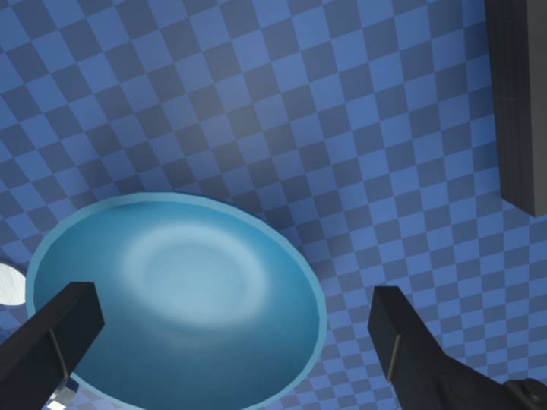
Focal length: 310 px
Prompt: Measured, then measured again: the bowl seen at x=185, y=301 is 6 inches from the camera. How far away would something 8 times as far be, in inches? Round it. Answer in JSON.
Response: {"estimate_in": 48}

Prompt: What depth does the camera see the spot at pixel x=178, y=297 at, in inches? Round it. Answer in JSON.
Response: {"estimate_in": 6}

